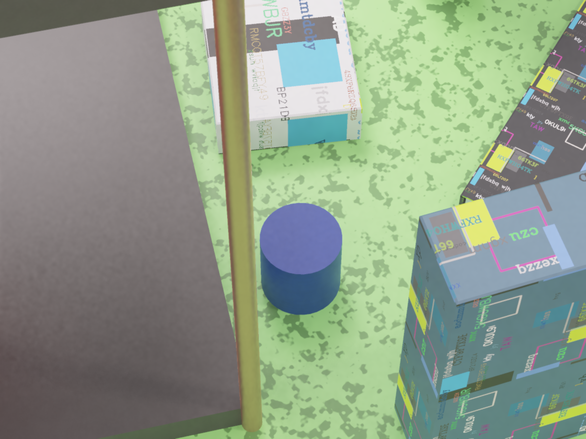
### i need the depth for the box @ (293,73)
795 mm.

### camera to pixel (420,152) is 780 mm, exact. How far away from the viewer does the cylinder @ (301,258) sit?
705 mm.

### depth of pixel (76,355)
705 mm.

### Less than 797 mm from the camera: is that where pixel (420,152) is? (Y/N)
Y.

